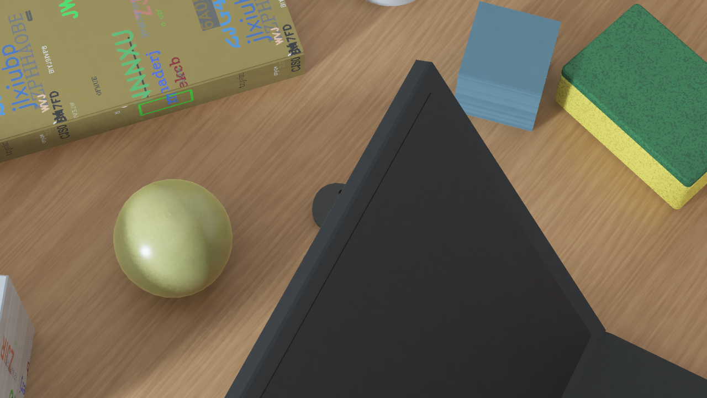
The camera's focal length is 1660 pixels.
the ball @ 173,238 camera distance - 76.9cm.
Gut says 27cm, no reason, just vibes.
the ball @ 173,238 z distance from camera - 76.9cm.
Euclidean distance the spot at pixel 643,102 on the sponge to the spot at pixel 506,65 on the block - 7.1cm.
